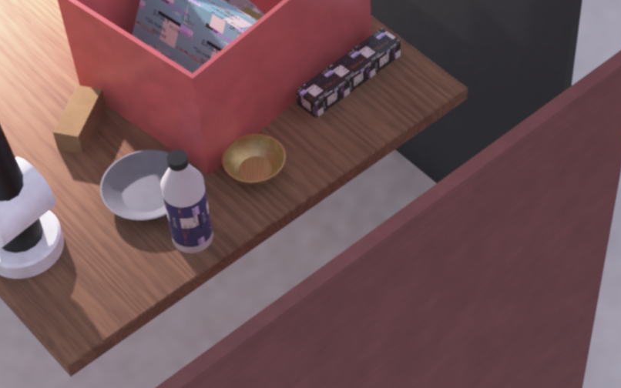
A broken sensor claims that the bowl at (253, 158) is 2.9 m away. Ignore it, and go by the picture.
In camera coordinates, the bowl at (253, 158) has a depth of 2.27 m.
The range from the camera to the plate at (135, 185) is 2.25 m.
